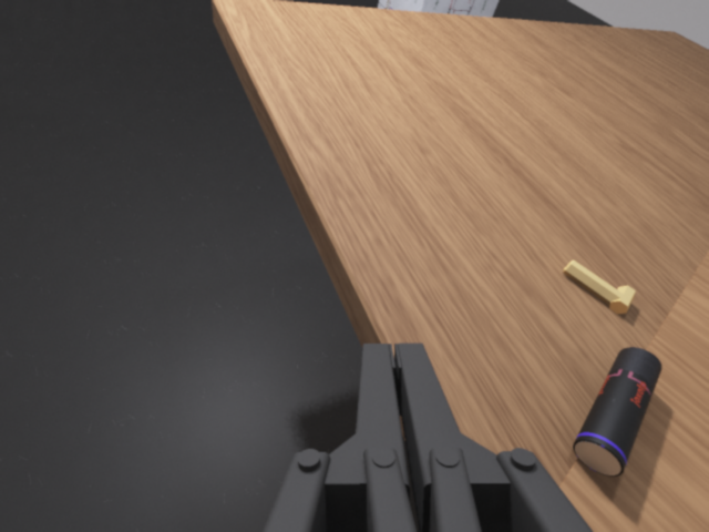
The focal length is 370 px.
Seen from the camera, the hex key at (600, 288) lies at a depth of 22 cm.
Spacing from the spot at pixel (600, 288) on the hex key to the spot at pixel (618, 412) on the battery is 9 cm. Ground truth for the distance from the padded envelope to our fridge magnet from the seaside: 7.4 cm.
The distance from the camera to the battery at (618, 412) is 16 cm.
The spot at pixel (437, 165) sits 29 cm from the camera.
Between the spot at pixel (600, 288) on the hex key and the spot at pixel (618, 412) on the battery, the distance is 9 cm.
